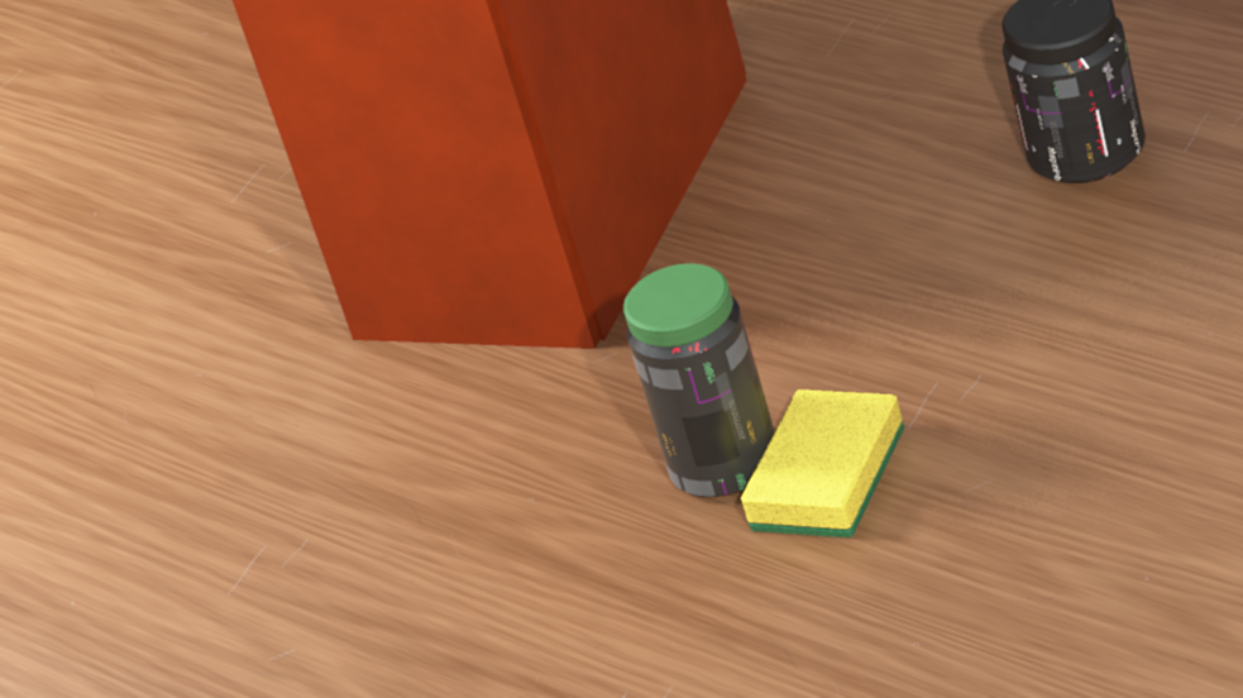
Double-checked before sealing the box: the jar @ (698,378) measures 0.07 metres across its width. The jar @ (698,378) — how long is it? 0.15 metres
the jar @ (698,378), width 0.07 metres
